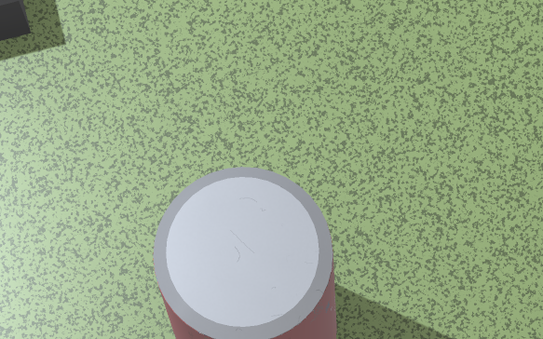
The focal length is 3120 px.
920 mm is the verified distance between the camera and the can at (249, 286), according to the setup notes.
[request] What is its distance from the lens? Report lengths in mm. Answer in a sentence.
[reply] Along the camera's viewing axis, the can at (249, 286) is 920 mm out.
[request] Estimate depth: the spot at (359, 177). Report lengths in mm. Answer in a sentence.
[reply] Along the camera's viewing axis, the spot at (359, 177) is 1065 mm out.
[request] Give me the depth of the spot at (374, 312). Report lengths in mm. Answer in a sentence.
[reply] Along the camera's viewing axis, the spot at (374, 312) is 1054 mm out.
